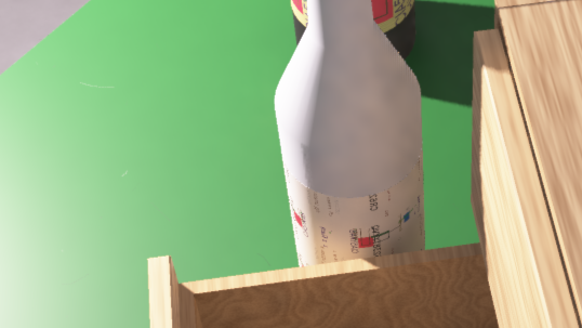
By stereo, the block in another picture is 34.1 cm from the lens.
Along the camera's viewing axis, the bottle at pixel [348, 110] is 66.6 cm out.
